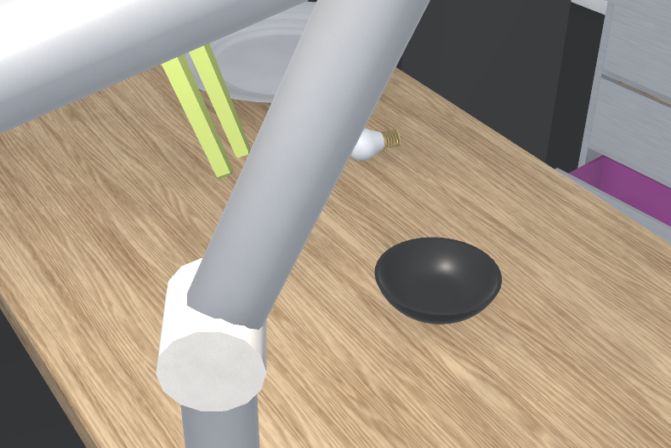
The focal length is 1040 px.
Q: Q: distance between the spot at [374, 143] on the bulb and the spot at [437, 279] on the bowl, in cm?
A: About 18.9cm
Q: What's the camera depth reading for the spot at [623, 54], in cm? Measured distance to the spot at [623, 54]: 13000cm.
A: That 13000cm doesn't fit this picture. I'd estimate 199.1cm.
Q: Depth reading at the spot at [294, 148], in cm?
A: About 46.4cm
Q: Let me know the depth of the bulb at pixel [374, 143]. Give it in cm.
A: About 97.6cm
